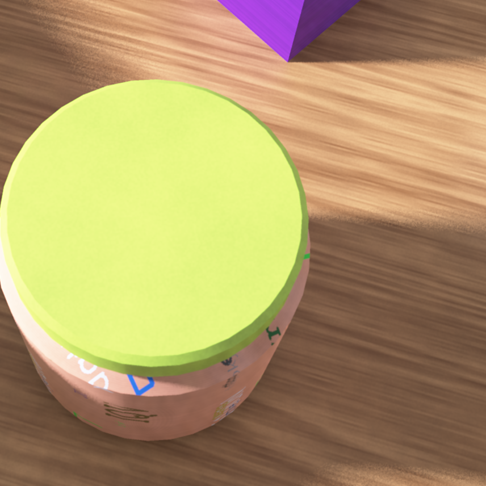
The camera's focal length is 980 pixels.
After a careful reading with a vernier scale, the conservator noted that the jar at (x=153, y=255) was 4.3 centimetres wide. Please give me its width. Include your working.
Actual size ≈ 4.3 cm (from the question)
No estimate is needed, so the answer is 4.3 cm.
